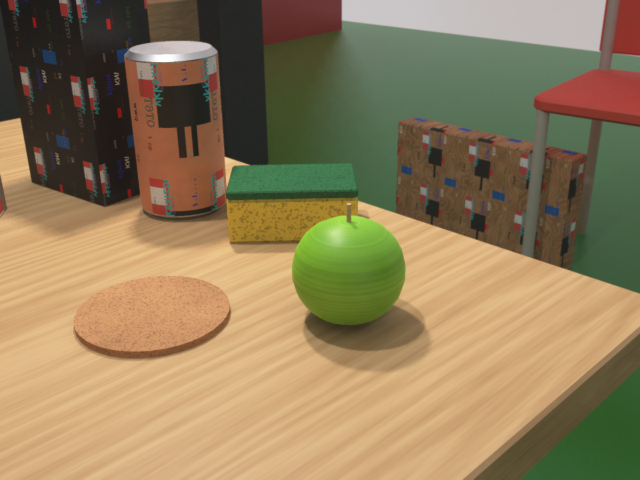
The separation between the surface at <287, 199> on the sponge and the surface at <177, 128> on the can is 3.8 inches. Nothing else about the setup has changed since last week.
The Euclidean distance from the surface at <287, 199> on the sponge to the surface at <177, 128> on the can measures 3.8 inches.
